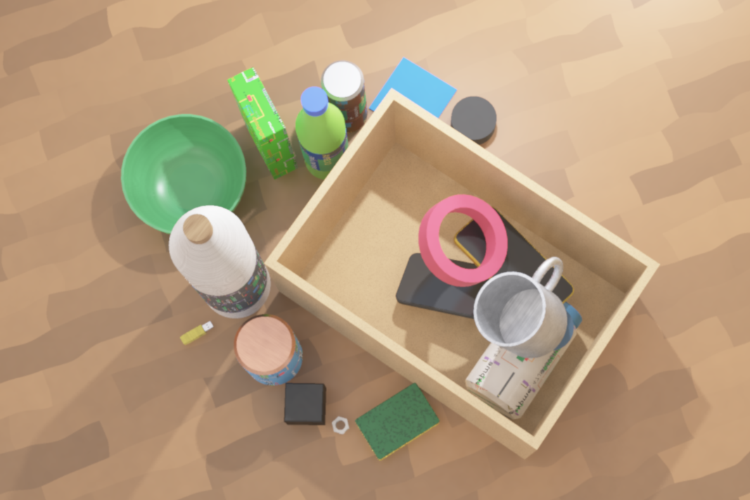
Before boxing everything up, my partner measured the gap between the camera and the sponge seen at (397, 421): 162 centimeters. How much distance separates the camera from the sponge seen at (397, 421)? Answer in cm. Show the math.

Distance from the camera ≈ 162.0 cm (given)
So the depth is 162.0 cm.
